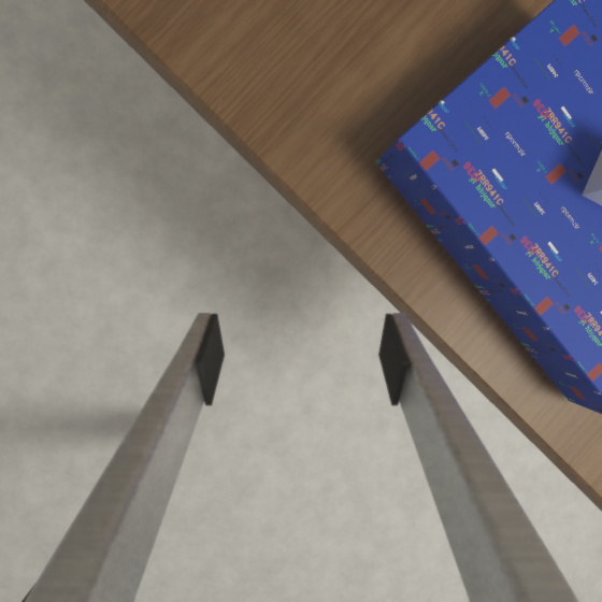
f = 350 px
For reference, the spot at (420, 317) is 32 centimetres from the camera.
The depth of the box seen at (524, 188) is 26.6 centimetres.
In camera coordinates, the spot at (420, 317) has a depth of 32 centimetres.
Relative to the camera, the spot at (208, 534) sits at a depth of 149.8 centimetres.
